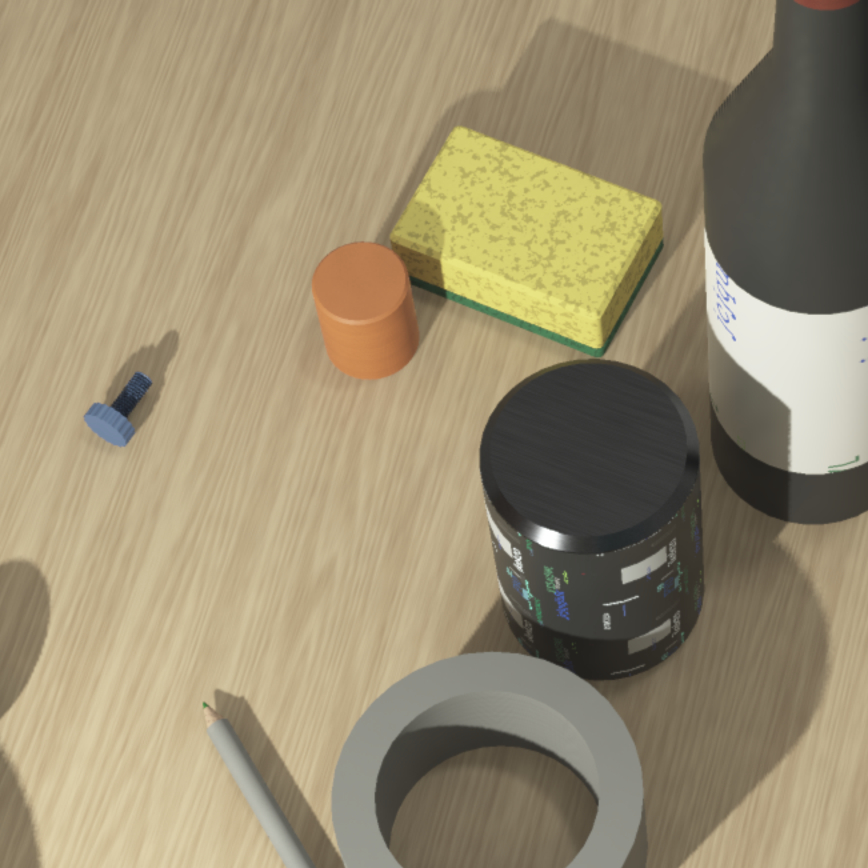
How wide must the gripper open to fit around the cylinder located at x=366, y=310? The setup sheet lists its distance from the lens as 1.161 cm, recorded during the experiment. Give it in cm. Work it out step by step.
1.161 cm can't be right, so I'll go by the picture.
Depth ≈ 116.1 cm
Opposite edges: (319, 319), (412, 301)
Size in the image = √((412 - 319)² + (319 - 301)²) = 95 px
Focal length ≈ 3150 px
Actual size = depth × size in the image / focal length = 116.1 × 95 / 3150 = 3.5 cm
